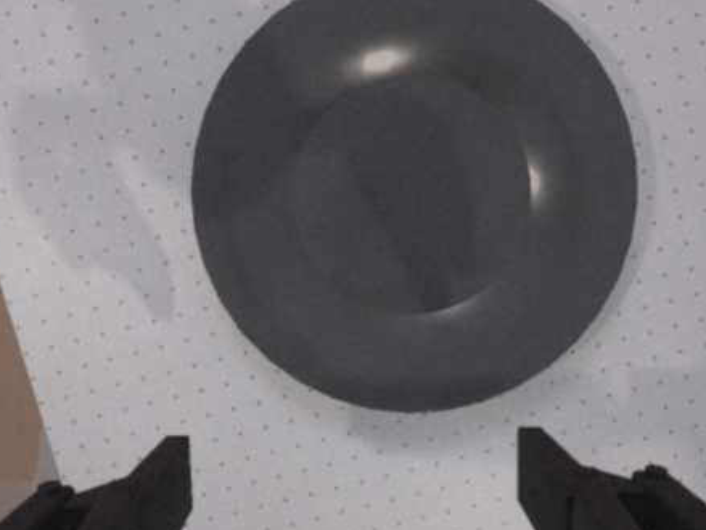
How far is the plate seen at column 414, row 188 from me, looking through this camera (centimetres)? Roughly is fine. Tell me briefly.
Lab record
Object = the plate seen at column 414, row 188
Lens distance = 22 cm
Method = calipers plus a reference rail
22 cm.
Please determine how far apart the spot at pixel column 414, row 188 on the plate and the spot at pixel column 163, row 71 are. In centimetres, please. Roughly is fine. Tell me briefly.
10 cm
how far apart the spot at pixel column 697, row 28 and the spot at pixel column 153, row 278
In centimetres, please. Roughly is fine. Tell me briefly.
It comes to 21 cm.
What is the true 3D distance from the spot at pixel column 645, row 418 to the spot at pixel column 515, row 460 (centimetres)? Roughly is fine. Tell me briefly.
5 cm
